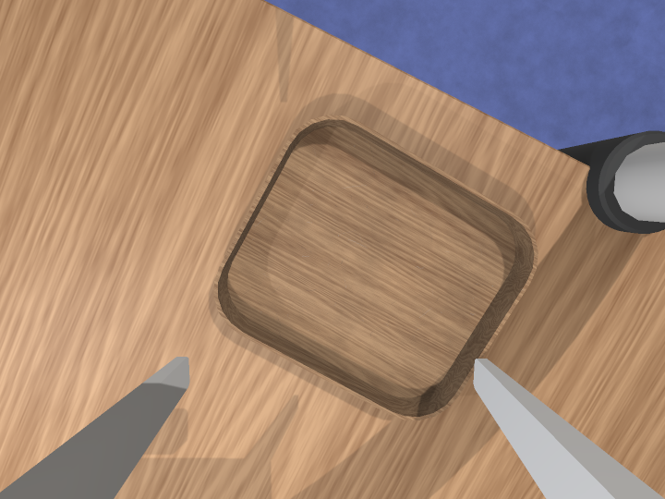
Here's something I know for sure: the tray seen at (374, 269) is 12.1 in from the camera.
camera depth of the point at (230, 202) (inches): 11.9
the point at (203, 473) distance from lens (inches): 13
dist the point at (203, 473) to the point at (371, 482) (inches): 5.4
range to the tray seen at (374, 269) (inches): 12.1
